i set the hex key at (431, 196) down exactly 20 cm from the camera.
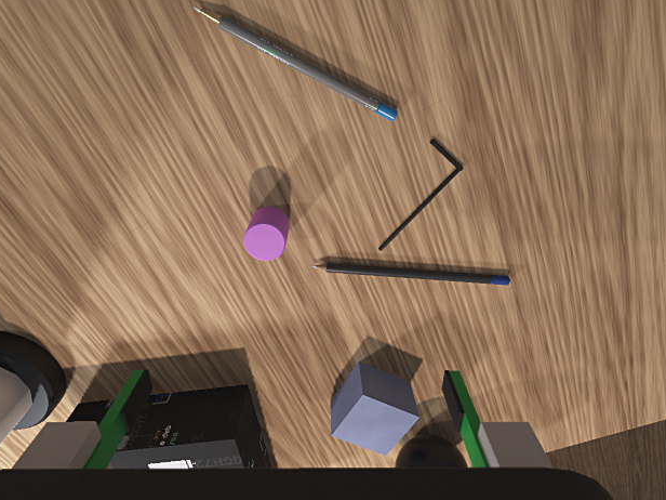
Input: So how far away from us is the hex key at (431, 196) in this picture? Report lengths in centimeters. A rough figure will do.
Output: 20 cm
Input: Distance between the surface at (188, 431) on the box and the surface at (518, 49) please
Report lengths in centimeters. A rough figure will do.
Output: ~26 cm
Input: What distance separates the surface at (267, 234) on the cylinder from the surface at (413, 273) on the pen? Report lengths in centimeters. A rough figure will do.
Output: ~8 cm
